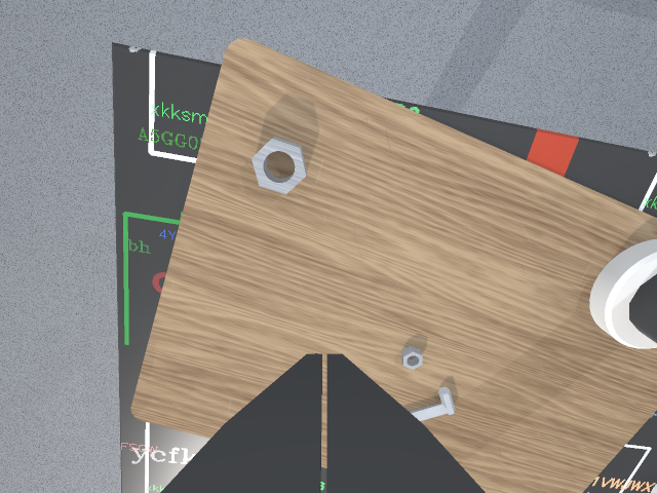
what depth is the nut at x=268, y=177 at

24.2 cm

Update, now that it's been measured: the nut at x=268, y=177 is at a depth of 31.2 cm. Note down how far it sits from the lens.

31.2 cm

